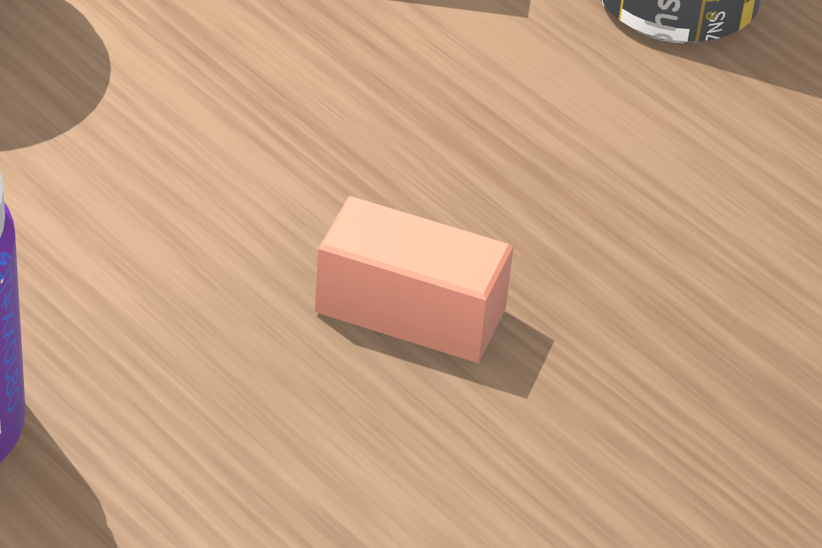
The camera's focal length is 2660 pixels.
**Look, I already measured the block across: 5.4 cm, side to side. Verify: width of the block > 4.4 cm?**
yep

